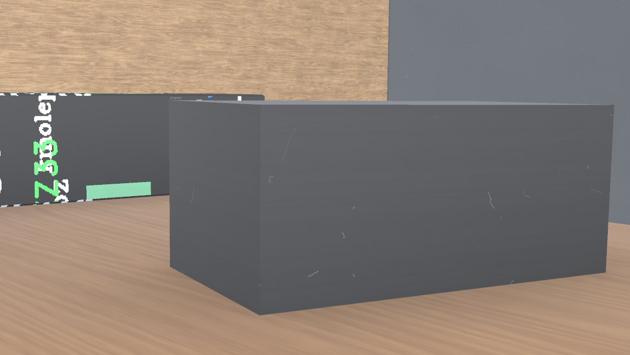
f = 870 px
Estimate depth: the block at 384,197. About 18.4 centimetres from the camera.
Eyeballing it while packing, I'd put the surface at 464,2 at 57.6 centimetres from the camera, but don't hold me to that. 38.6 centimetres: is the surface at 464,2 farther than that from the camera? yes
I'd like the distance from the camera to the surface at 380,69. That's 433.1 centimetres.
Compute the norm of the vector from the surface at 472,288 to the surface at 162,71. About 336.3 centimetres apart.
